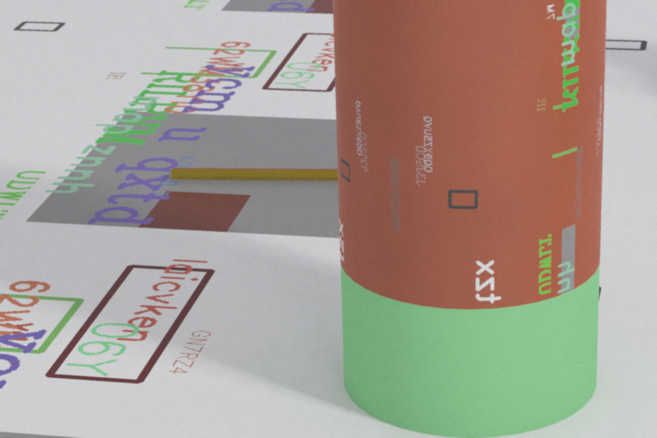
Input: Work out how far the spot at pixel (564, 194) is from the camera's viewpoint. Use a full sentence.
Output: Measured from the camera, the spot at pixel (564, 194) is 0.531 meters away.
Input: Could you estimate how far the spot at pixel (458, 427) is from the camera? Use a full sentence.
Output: Seen from the camera, the spot at pixel (458, 427) lies at a depth of 0.548 meters.
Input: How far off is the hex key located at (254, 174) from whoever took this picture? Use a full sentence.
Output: The distance from the camera to the hex key located at (254, 174) is 0.744 meters.
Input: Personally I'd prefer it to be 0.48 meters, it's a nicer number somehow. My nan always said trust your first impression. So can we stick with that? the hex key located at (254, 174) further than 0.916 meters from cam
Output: nope
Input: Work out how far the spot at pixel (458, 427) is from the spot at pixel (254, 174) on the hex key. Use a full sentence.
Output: Between the spot at pixel (254, 174) on the hex key and the spot at pixel (458, 427), the distance is 0.22 meters.
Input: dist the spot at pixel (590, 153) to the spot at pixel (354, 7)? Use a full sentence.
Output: From the spot at pixel (590, 153) to the spot at pixel (354, 7) it is 0.077 meters.
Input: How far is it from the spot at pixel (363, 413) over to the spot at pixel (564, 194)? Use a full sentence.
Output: The Euclidean distance from the spot at pixel (363, 413) to the spot at pixel (564, 194) measures 0.09 meters.
